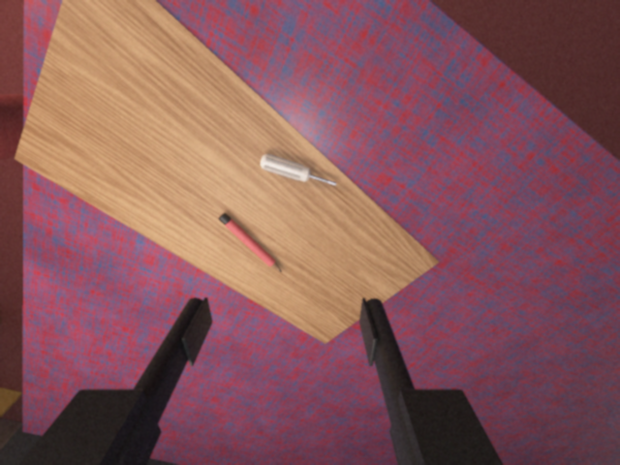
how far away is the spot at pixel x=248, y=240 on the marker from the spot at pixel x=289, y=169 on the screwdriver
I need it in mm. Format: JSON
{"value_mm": 114}
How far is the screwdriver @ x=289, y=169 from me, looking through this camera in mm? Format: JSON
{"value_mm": 286}
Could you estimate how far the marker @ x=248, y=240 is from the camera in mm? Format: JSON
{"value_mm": 340}
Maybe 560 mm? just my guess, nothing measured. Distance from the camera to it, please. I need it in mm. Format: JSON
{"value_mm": 340}
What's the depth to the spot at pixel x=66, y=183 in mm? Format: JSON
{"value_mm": 313}
